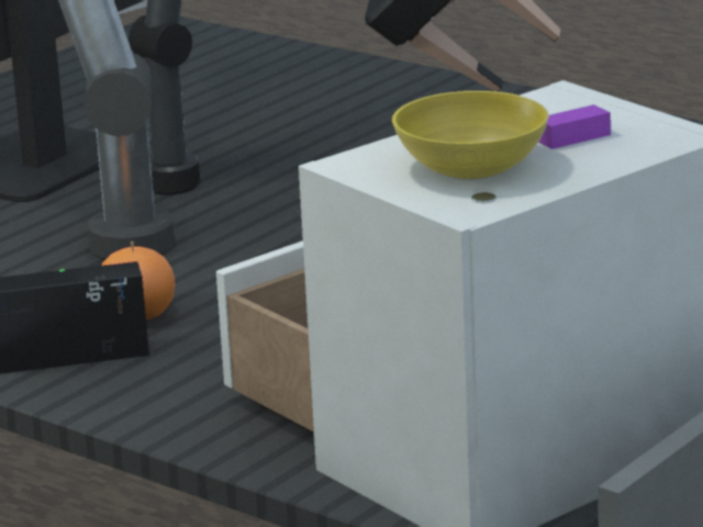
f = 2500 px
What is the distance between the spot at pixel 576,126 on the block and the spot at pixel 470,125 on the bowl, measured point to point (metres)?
approximately 0.09 metres
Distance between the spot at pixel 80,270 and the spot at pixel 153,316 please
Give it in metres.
approximately 0.12 metres
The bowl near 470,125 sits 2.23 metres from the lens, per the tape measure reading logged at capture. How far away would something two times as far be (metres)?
4.46 metres
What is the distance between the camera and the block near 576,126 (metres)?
approximately 2.22 metres
